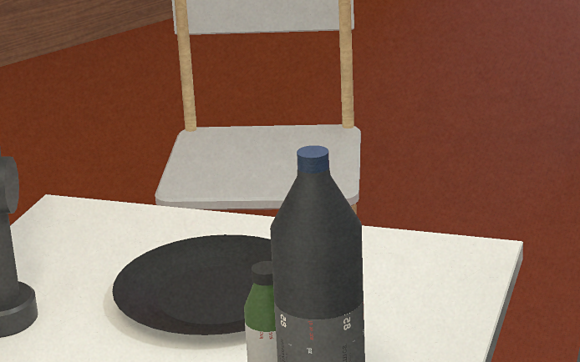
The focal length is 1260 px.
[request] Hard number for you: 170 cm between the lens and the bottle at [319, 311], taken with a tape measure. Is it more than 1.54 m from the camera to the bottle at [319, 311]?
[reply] yes
